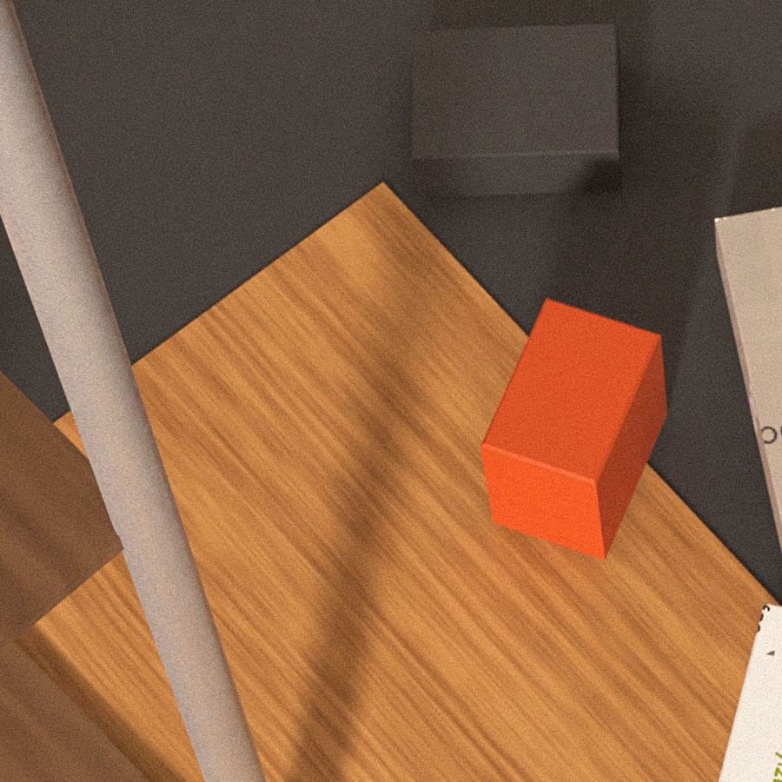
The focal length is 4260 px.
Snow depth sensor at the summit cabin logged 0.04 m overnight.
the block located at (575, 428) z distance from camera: 1.35 m.
